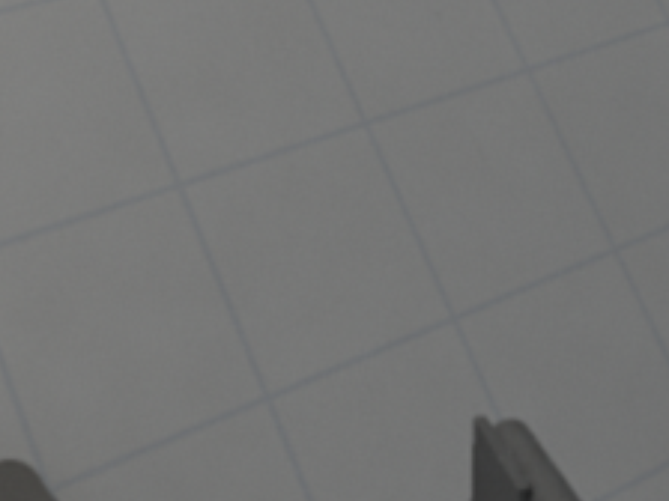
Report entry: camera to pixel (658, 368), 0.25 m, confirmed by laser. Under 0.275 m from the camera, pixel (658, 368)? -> yep
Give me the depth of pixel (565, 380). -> 0.24 m
